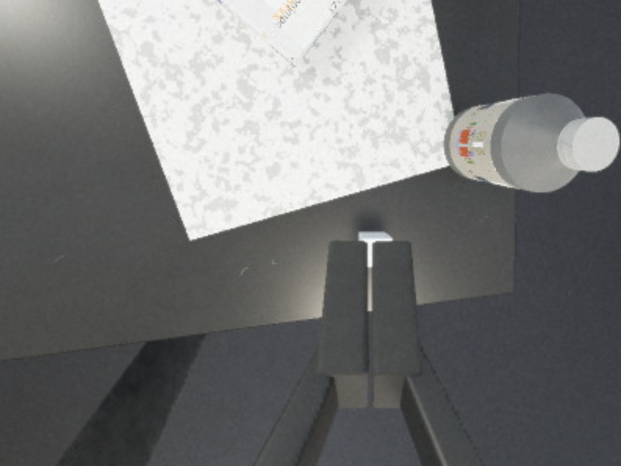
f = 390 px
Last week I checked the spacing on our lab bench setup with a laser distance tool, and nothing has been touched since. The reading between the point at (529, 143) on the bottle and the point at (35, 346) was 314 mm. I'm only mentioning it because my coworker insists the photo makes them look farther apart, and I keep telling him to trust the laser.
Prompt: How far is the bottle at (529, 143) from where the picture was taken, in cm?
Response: 16.7

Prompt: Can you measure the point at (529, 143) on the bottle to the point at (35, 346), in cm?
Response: 31.4

